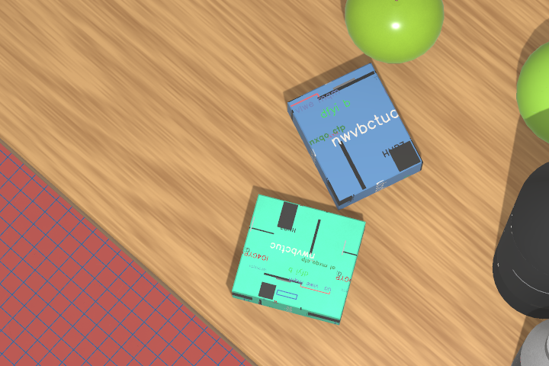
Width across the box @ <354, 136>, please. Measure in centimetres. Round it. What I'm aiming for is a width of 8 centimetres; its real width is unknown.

Just about 7 centimetres.

